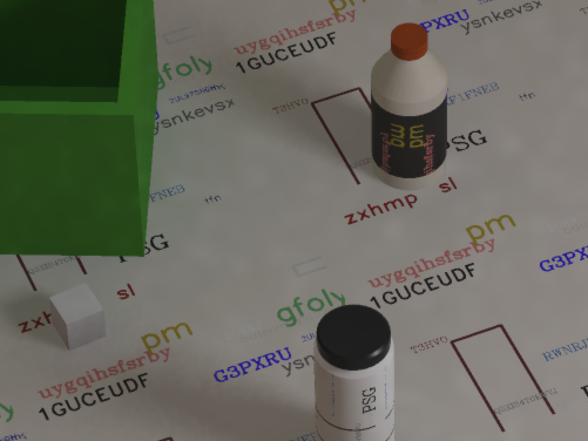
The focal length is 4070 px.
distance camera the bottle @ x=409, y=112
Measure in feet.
11
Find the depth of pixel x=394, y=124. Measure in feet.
11
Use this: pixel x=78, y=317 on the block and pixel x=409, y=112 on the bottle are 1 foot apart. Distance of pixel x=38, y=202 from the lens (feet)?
10
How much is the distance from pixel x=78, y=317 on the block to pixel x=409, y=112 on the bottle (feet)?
1
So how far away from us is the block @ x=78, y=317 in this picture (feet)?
10
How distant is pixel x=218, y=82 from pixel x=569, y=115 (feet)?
1
